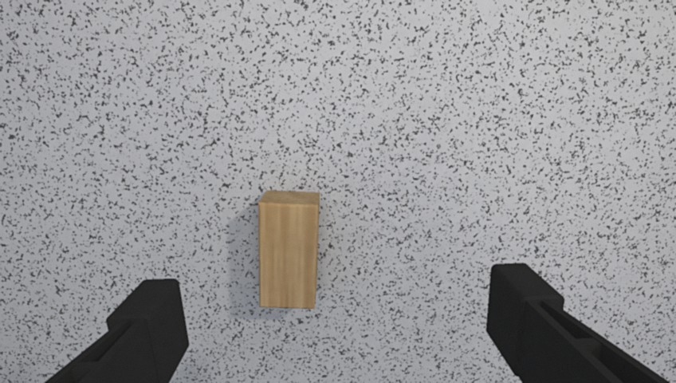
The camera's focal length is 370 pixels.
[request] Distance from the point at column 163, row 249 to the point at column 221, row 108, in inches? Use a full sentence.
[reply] Taking depth into account, the point at column 221, row 108 and the point at column 163, row 249 are 3.8 inches apart.
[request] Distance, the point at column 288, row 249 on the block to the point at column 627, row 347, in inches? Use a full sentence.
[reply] The point at column 288, row 249 on the block and the point at column 627, row 347 are 9.5 inches apart.
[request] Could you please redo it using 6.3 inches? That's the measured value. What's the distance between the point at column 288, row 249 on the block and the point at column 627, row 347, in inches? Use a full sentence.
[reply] The 3D distance between the point at column 288, row 249 on the block and the point at column 627, row 347 comes to 6.3 inches.
